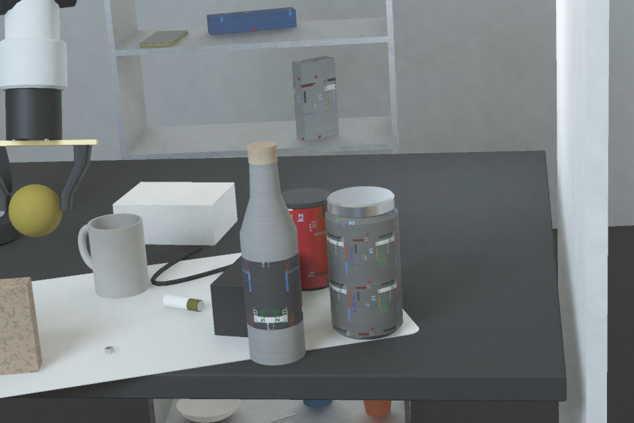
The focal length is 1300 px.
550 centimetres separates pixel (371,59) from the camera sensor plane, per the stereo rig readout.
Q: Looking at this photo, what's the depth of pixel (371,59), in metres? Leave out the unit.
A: 5.5
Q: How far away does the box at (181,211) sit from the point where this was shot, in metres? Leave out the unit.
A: 2.25
